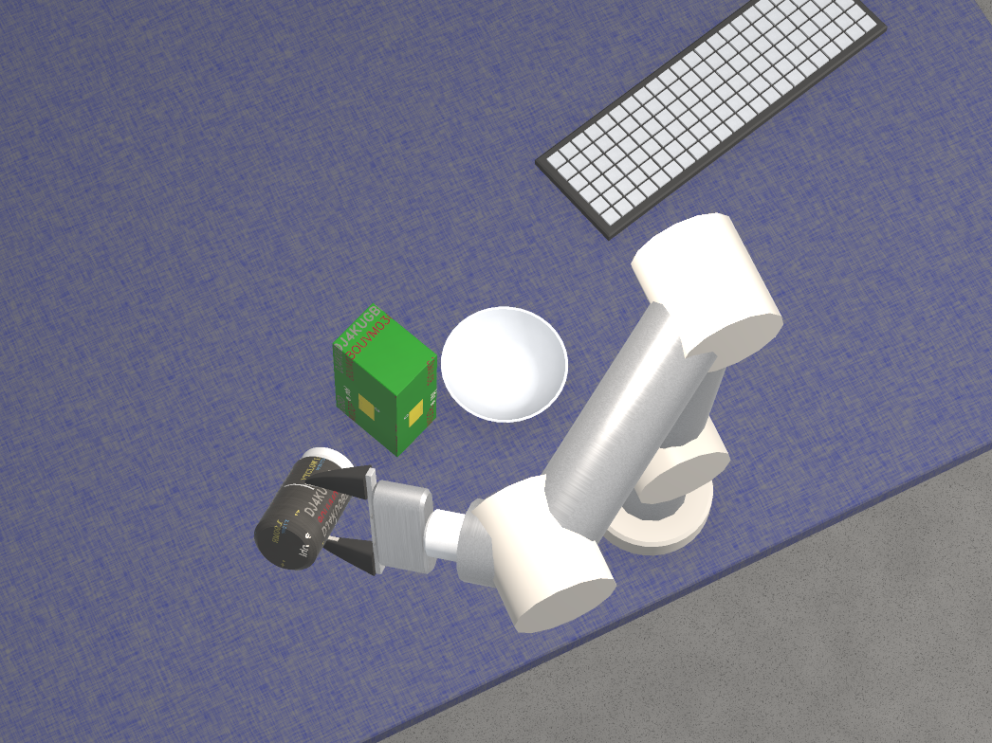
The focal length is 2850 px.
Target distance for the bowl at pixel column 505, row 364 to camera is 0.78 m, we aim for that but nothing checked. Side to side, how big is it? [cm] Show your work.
Depth ≈ 317.9 cm
Edges: (441, 364), (567, 364)
Span in pixels = 567 - 441 = 126 px
Physical span = depth × span in pixels / focal length = 317.9 × 126 / 2850 = 14.1 cm
